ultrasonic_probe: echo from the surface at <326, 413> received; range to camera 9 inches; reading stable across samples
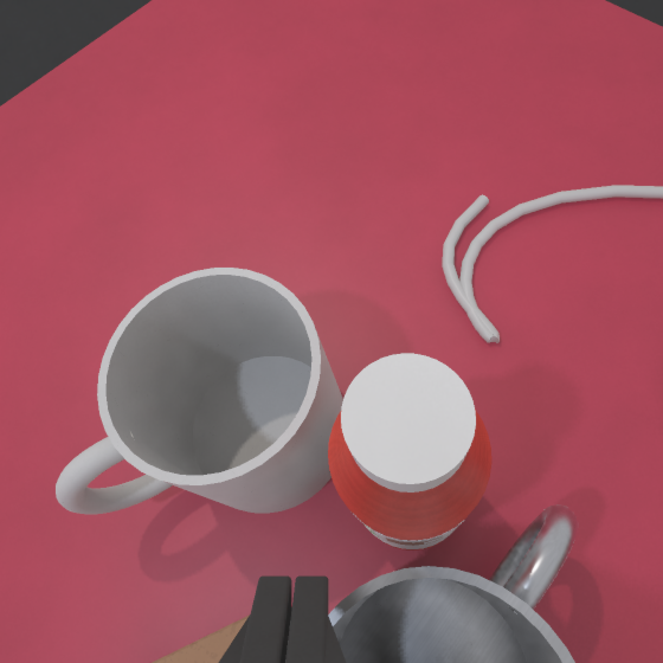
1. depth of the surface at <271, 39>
17 inches
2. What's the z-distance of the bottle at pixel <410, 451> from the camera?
5 inches
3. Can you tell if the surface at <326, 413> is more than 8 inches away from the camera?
Yes
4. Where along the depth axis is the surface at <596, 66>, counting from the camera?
15 inches
